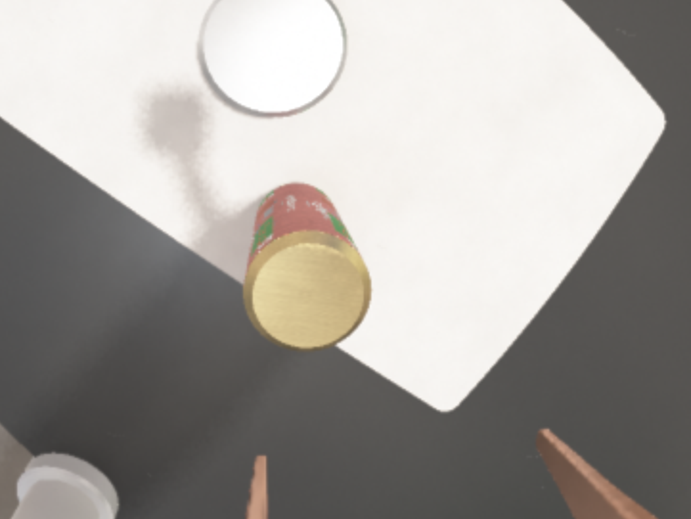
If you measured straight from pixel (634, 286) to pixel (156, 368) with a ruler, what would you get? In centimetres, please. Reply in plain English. approx 38.2 centimetres
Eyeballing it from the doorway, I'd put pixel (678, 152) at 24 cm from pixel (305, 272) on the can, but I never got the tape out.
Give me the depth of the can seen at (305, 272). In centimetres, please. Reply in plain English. That's 20.6 centimetres.
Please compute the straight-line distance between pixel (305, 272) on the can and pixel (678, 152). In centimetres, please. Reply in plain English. My estimate is 33.9 centimetres.
